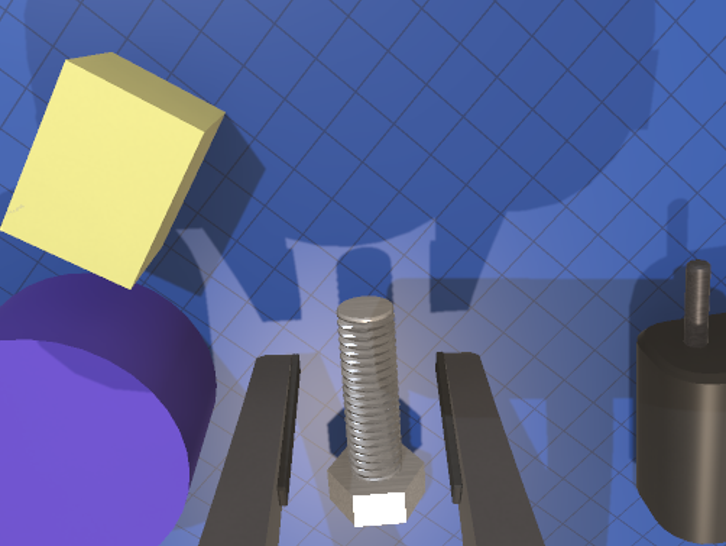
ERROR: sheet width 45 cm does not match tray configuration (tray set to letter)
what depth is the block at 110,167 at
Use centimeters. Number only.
11
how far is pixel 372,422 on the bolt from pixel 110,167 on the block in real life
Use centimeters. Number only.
7.1
